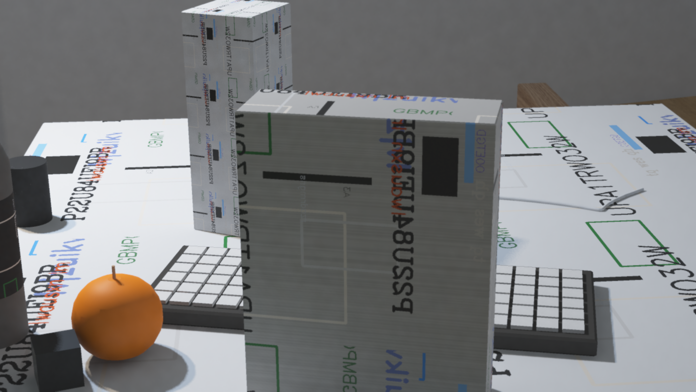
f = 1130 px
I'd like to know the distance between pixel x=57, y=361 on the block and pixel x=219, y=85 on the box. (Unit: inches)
12.8 inches.
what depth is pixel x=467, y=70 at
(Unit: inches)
180.7 inches.
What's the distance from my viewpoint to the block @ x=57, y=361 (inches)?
30.8 inches.
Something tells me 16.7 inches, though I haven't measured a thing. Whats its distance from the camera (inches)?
30.8 inches.
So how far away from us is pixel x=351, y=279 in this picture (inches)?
28.4 inches.
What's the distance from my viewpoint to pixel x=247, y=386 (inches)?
30.1 inches.
